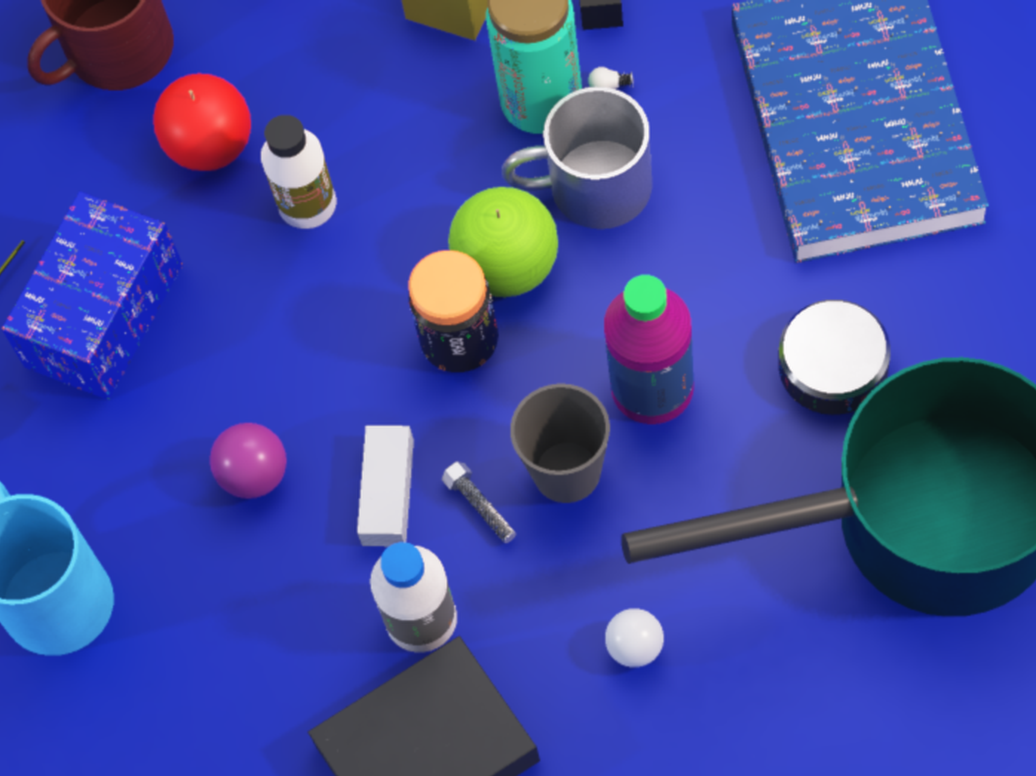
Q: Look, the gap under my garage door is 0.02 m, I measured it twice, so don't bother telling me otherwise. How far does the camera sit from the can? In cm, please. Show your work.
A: True size ≈ 8.3 cm
Edge pixels: (779, 357), (889, 357)
Size in pixels = 889 − 779 = 110 px
Focal length ≈ 2540 px
Distance from the camera = focal length × true size ÷ size in pixels = 2540 × 8.3 ÷ 110 = 191.7 cm
